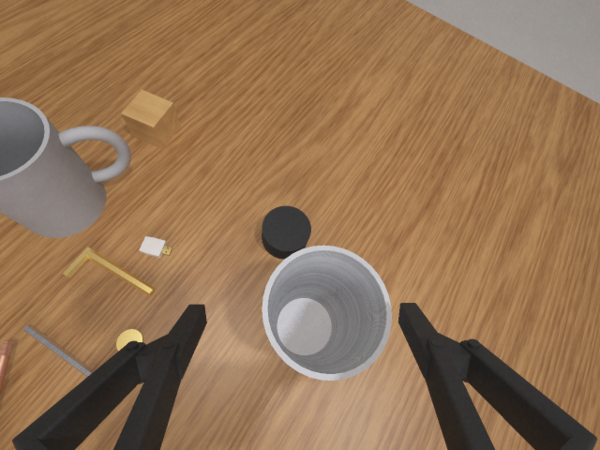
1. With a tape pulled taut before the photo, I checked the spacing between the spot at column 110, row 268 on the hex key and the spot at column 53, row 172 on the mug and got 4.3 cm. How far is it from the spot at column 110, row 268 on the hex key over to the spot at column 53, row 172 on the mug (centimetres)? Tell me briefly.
That's given as 4.3 cm.
